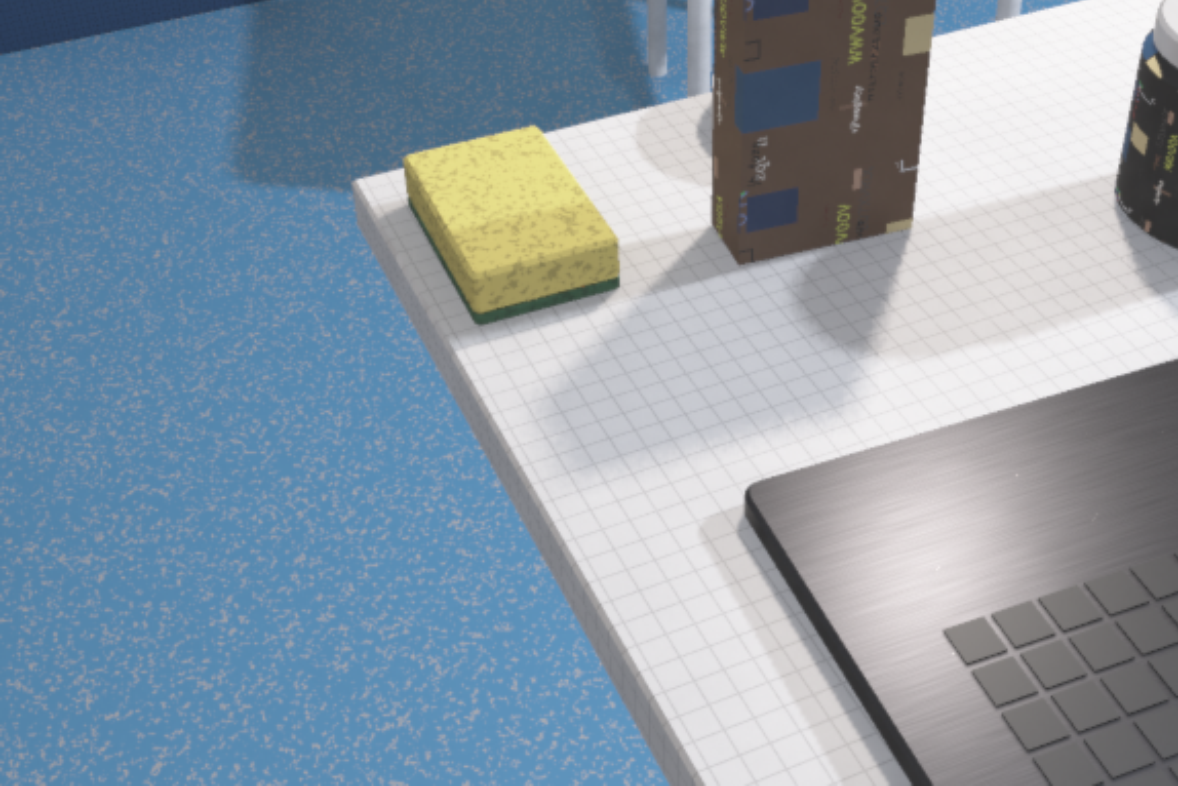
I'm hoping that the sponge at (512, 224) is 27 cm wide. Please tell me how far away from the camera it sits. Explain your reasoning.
True size ≈ 7.4 cm
Opposite edges: (432, 243), (590, 201)
Size in pixels = √((590 − 432)² + (243 − 201)²) = 163 px
Focal length ≈ 1640 px
Distance = focal length × true size / size in pixels = 1640 × 7.4 / 163 = 74.5 cm
